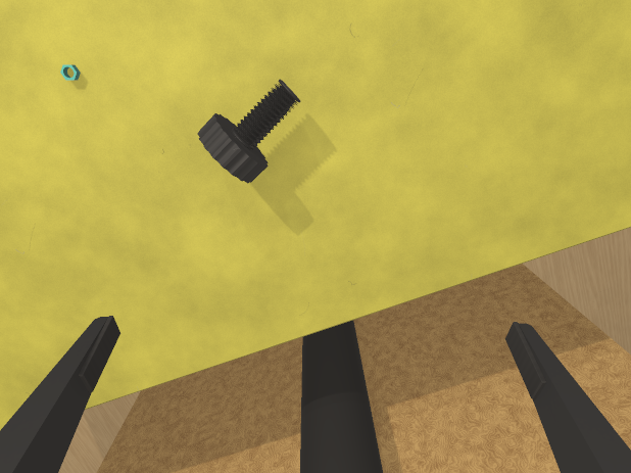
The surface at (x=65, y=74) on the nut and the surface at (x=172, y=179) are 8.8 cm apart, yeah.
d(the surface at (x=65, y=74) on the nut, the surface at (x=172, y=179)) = 8.8 cm.
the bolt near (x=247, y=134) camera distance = 24.4 cm.
